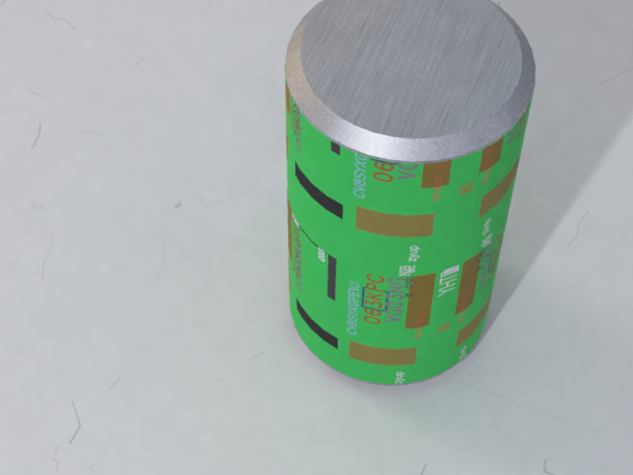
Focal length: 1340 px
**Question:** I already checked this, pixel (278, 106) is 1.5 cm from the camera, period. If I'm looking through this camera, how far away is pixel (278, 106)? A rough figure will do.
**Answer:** About 50 cm, going by the photo. Is 1.5 cm a typo?

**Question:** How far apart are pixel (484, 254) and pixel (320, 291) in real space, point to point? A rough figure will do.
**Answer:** Close to 5 cm.

